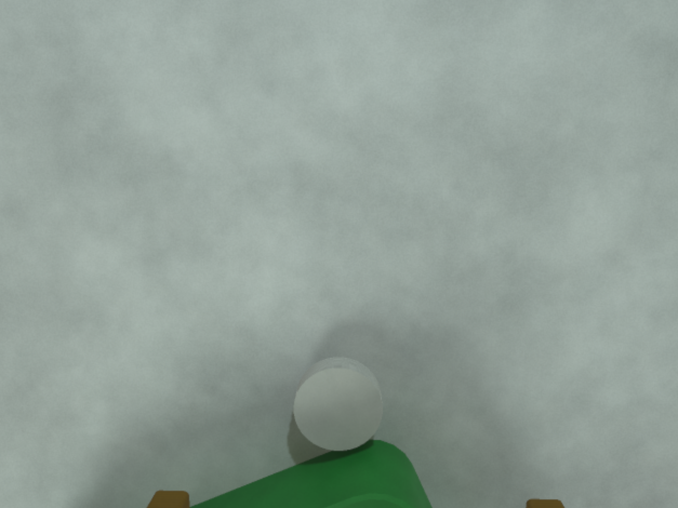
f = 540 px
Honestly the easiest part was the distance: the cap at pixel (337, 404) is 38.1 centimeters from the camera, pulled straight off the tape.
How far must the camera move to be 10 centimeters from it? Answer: 28.1 centimeters
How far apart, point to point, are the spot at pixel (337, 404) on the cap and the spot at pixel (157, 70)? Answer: Approx. 25.8 centimeters
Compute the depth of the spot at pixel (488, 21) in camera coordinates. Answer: Approx. 35.1 centimeters
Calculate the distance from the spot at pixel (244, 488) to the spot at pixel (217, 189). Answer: Approx. 22.6 centimeters
